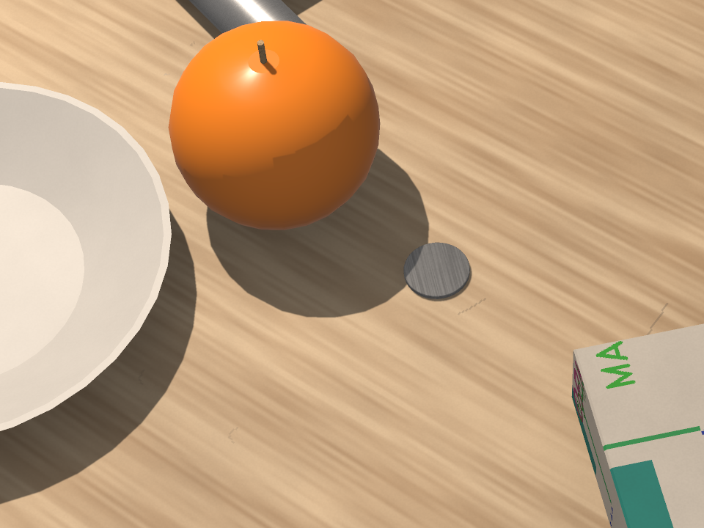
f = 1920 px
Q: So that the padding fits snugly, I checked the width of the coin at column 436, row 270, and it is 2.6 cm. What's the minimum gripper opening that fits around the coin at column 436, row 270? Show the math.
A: True size = 2.6 cm (your figure)
So the width is 2.6 cm.
